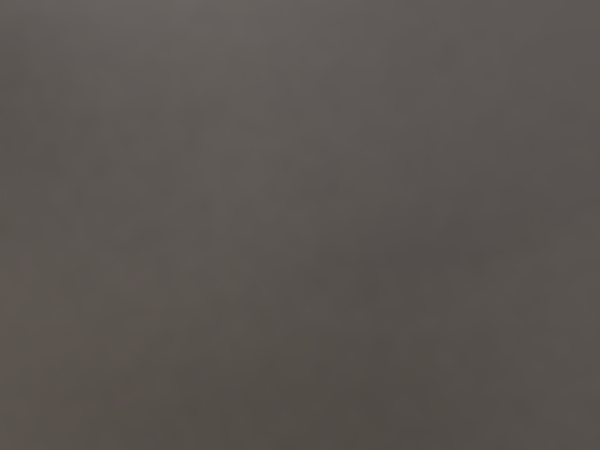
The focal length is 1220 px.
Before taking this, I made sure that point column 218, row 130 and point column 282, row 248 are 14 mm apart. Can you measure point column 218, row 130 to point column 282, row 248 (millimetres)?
I get 14 mm.

